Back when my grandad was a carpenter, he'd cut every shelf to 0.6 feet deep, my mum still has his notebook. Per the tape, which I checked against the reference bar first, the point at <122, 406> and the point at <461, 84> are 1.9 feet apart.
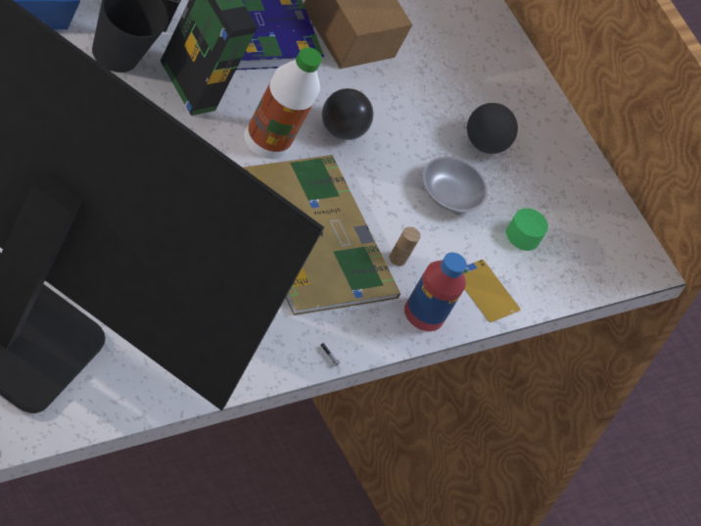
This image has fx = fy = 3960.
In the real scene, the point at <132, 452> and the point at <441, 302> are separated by 2.5 feet, point to point.
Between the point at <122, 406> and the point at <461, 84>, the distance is 1.9 feet.
